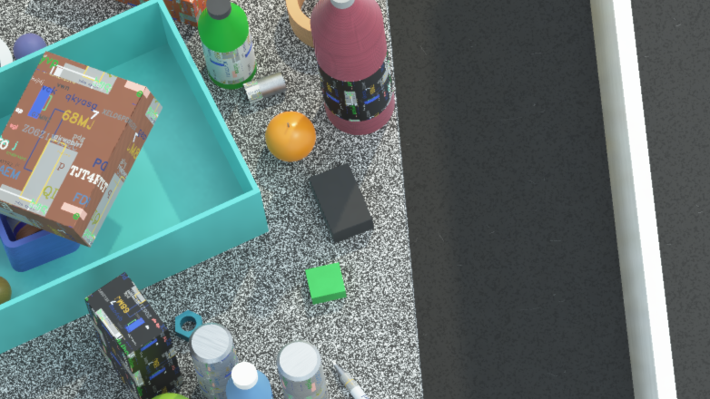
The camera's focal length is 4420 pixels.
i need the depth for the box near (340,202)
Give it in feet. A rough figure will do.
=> About 18 ft.
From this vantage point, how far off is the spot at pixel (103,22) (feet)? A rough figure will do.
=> About 18 ft.
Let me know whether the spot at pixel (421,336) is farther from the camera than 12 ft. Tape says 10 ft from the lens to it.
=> Nope
